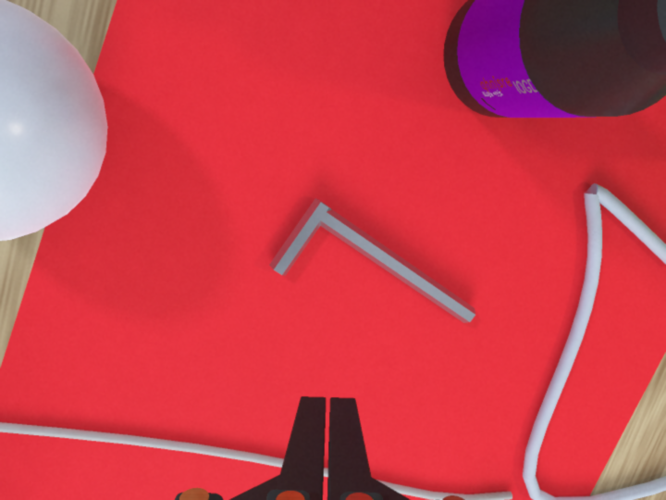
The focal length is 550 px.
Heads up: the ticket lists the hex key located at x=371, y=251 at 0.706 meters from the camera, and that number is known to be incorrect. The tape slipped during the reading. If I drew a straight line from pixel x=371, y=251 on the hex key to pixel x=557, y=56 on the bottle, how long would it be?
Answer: 0.102 meters
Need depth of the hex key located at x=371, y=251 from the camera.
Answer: 0.221 meters
